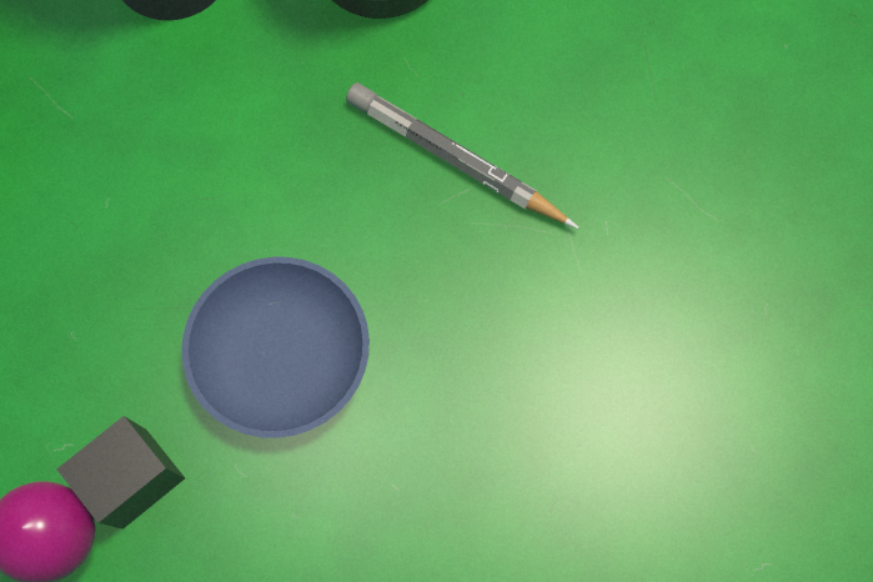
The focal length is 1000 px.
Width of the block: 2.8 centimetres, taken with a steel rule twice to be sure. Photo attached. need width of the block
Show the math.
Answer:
Real size = 2.8 cm (from the question)
There's nothing to calculate: the width is 2.8 cm.
